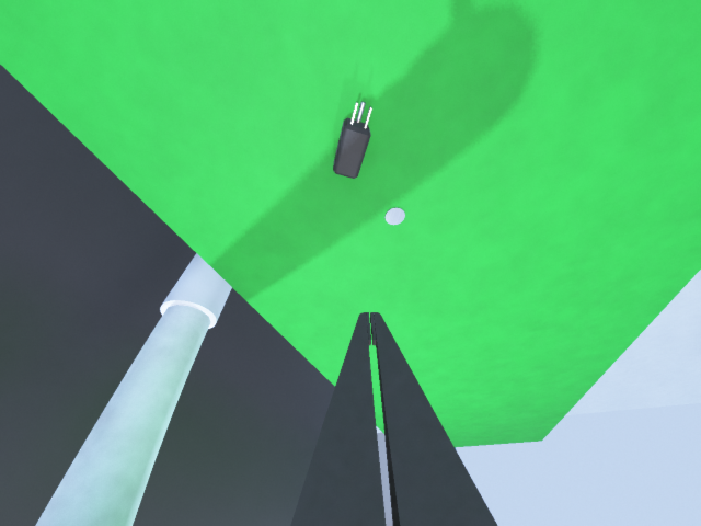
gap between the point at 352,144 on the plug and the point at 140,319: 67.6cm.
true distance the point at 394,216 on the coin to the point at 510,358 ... 68.7cm
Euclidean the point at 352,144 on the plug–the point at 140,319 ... 67.6cm
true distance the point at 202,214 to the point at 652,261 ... 84.5cm
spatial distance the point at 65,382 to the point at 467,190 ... 79.5cm
